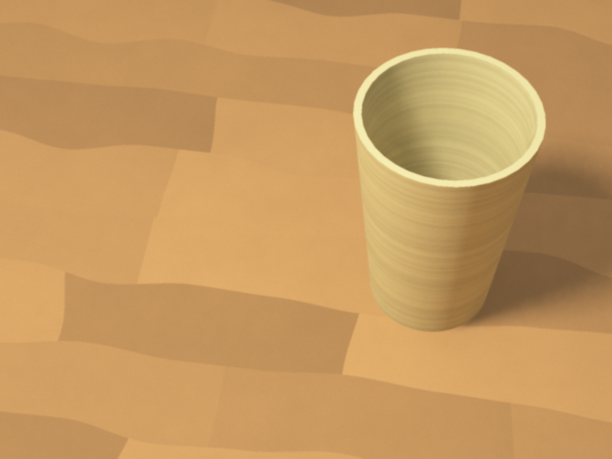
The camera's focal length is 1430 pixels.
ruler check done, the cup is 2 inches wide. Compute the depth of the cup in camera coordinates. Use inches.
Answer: 18
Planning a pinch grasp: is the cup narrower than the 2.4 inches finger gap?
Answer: yes
